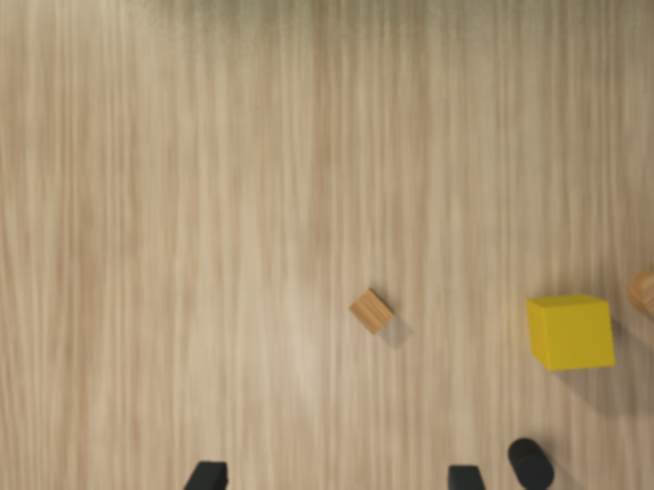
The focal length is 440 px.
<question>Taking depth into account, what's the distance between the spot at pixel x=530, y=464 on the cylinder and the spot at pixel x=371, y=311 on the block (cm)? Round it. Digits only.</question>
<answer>19</answer>
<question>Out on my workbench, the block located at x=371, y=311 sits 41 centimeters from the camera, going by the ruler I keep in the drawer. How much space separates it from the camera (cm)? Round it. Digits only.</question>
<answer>41</answer>
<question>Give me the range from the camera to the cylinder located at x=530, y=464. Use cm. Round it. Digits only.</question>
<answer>37</answer>
